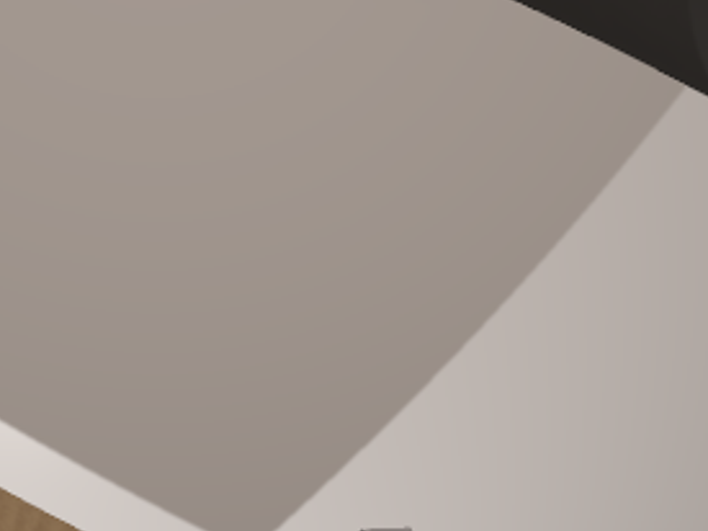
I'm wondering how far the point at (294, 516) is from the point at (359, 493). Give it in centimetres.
9.7
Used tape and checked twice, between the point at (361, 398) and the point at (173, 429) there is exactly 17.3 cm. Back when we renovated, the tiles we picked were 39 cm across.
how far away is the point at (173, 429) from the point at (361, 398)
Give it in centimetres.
17.3
